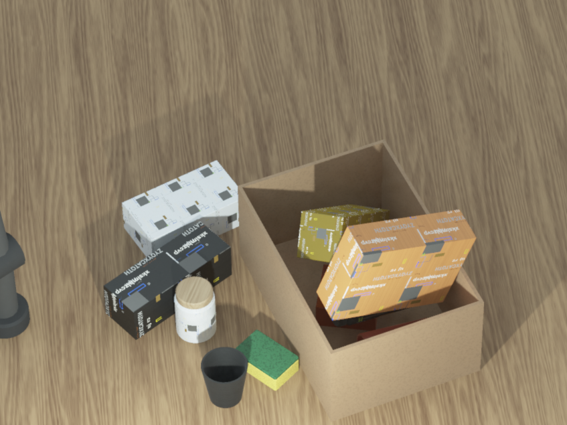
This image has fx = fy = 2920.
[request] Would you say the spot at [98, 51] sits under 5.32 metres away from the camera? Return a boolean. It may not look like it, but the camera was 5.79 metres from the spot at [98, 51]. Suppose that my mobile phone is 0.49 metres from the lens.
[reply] False
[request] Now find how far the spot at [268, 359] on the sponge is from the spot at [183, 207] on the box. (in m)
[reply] 0.37 metres
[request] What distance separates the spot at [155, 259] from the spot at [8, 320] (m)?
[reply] 0.29 metres
